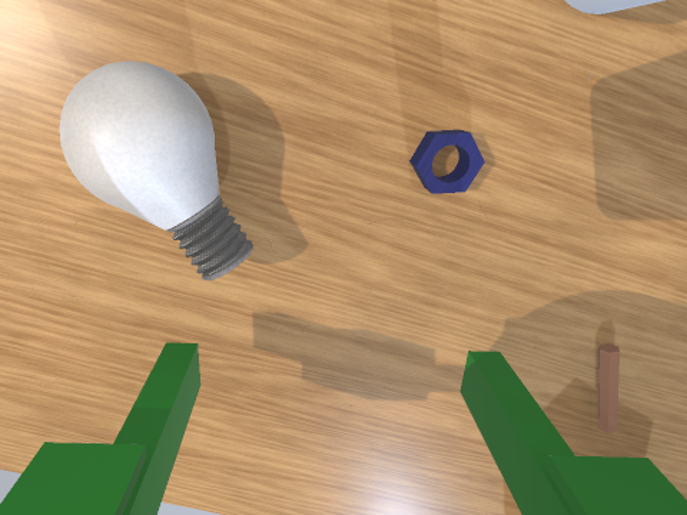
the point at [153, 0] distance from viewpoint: 10.5 cm
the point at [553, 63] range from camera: 12.2 cm
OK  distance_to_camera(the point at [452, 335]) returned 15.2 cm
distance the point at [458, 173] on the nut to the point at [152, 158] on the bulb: 8.2 cm
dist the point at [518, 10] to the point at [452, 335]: 9.7 cm
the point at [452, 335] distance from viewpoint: 15.2 cm
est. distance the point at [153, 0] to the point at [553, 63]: 10.6 cm
